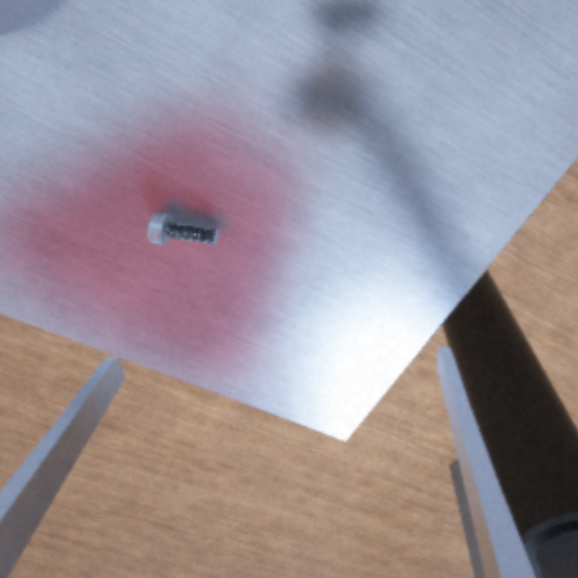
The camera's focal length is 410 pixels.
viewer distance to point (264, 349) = 0.26 meters
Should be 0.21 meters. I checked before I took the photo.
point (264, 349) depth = 0.21 meters
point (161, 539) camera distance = 1.326 meters
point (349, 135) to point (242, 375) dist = 0.131 meters
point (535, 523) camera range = 0.247 meters
